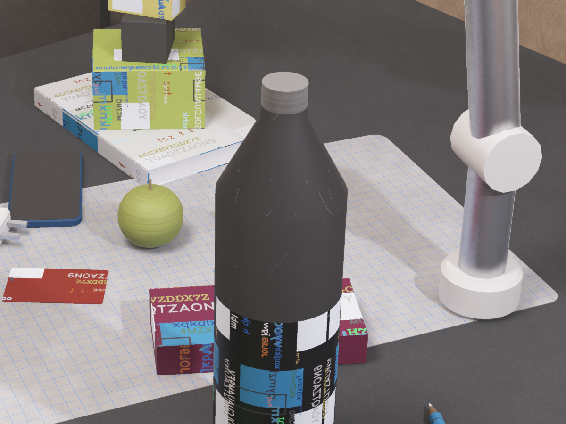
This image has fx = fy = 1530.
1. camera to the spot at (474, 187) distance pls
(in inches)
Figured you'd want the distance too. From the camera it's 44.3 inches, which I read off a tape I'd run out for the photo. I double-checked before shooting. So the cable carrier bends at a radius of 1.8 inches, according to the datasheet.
44.3 inches
